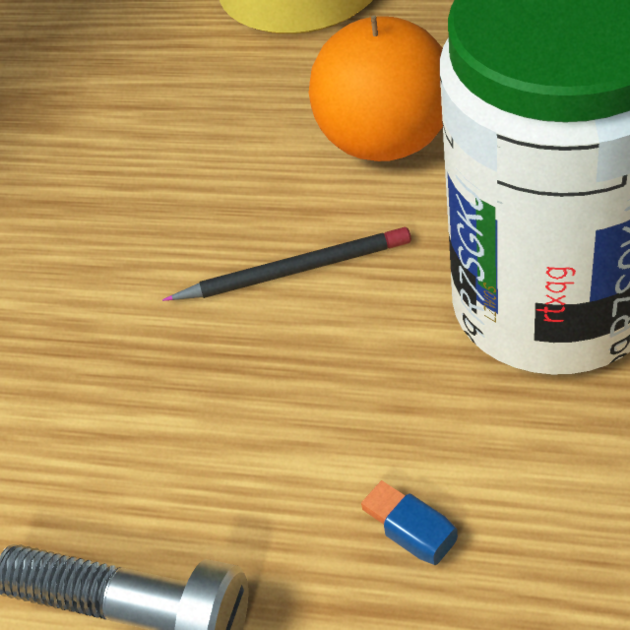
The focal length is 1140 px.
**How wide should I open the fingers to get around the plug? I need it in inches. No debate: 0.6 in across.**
0.6 in.

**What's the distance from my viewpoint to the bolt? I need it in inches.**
13.5 in.

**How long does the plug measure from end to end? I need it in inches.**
1.2 in.

